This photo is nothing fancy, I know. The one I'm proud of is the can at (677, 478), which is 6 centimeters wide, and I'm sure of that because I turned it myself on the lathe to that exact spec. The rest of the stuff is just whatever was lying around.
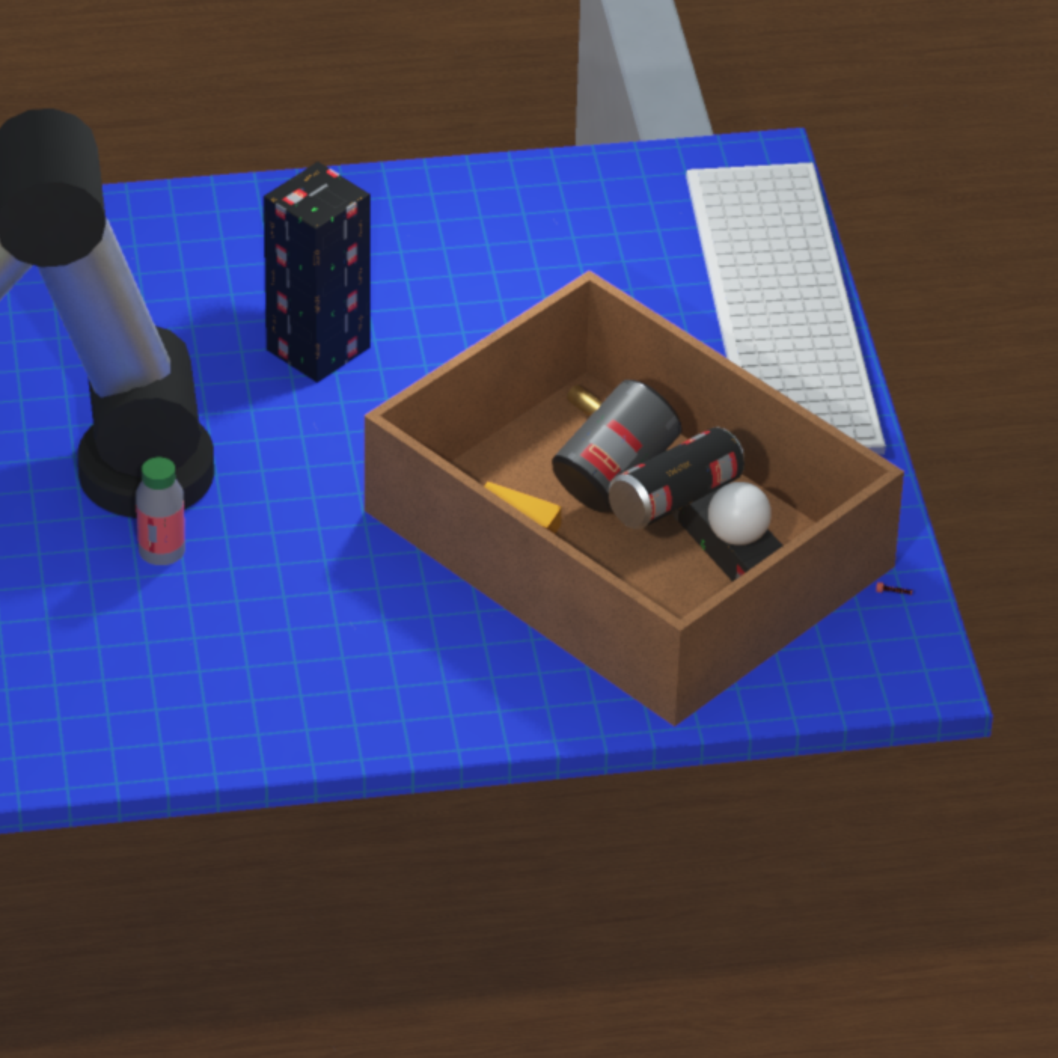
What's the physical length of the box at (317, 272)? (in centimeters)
25
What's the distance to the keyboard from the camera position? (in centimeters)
546
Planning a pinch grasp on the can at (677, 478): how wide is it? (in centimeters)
6
